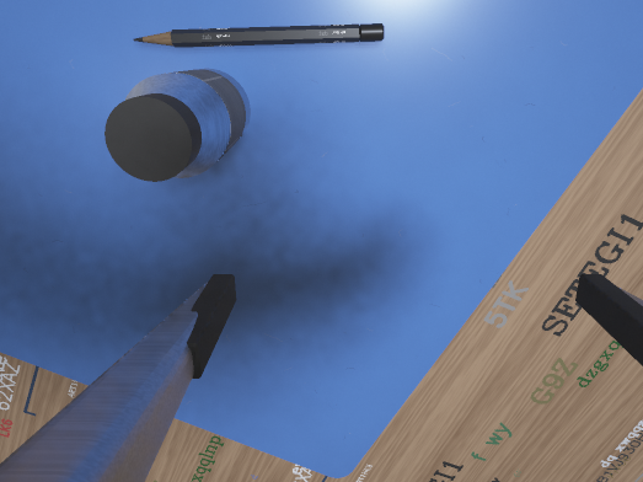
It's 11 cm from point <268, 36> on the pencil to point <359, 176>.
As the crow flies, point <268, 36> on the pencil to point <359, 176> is 11 cm.
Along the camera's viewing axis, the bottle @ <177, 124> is 19 cm out.
